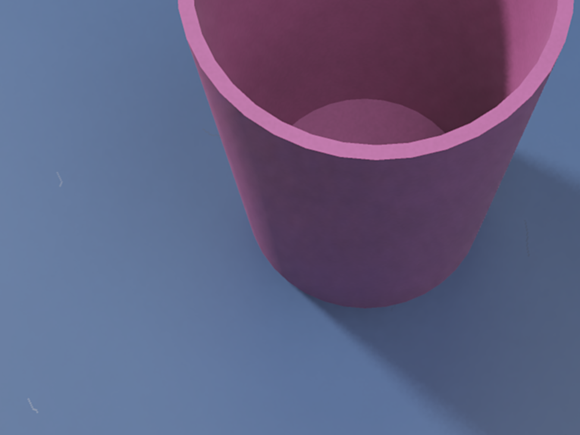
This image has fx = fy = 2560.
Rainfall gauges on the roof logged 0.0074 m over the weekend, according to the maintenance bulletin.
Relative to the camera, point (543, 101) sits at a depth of 0.591 m.
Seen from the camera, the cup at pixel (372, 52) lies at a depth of 0.57 m.
